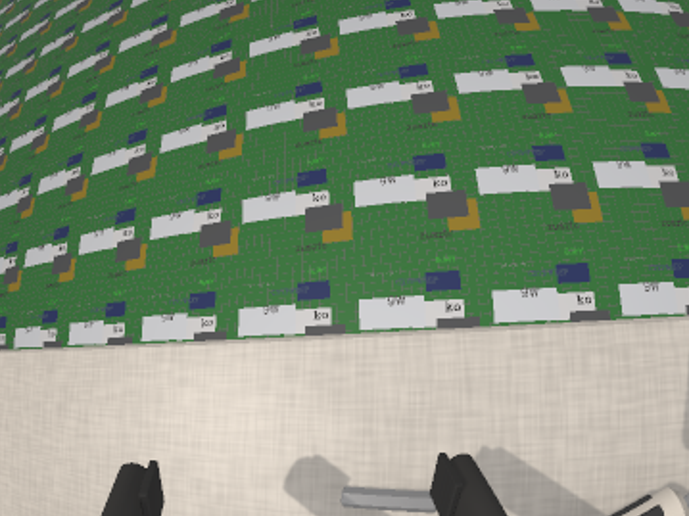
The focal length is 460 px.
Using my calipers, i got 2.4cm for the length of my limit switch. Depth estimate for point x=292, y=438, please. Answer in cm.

15.9 centimetres

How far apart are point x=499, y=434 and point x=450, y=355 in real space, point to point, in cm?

3.2 centimetres

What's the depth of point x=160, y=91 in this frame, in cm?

146.7 centimetres

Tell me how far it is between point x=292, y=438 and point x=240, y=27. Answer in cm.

160.6 centimetres

